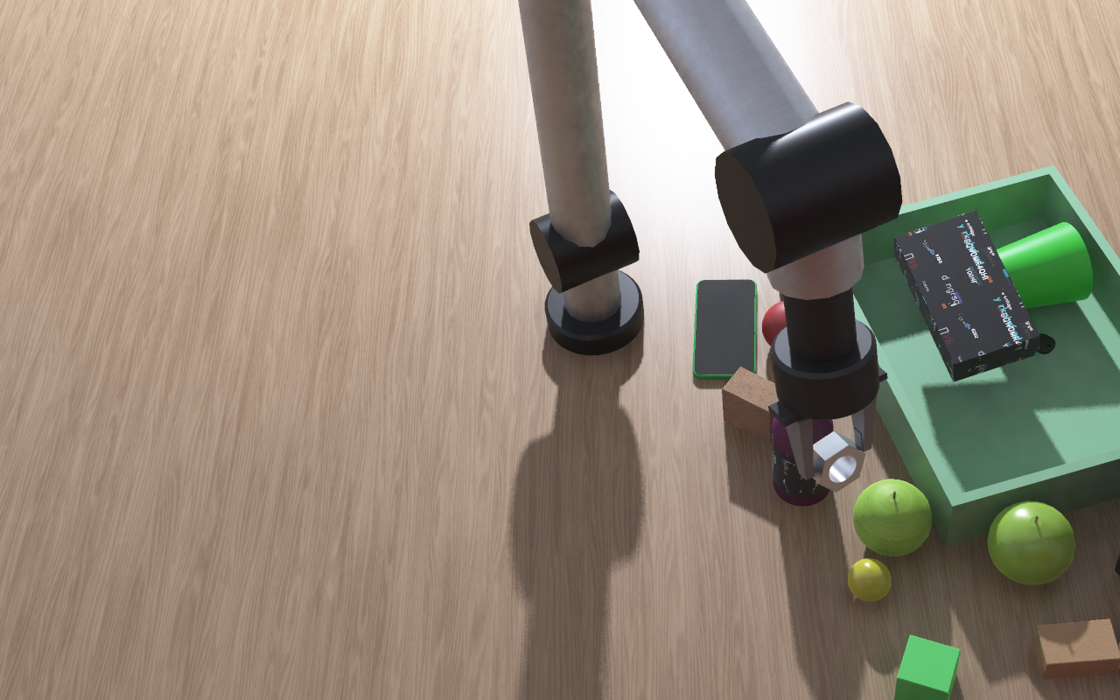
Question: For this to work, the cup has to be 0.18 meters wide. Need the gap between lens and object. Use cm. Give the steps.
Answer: Physical size ≈ 8.6 cm
Edge pixels: (1014, 285), (1088, 254)
Apparent size = √((1088 - 1014)² + (285 - 254)²) = 80 px
Focal length ≈ 1520 px
Depth = focal length × physical size / apparent size = 1520 × 8.6 / 80 = 163.4 cm
